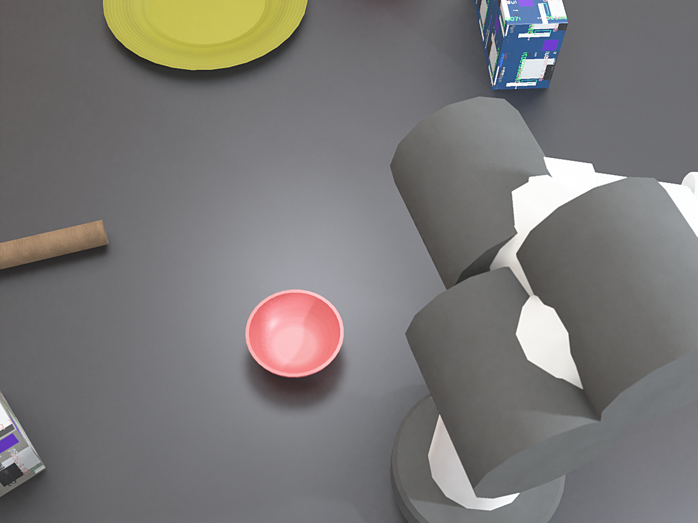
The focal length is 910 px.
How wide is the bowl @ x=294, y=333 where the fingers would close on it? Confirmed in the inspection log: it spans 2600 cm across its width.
That 2600 cm doesn't fit this picture. I'd estimate 8.4 cm.

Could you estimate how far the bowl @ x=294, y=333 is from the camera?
Roughly 85.1 cm from the viewpoint.

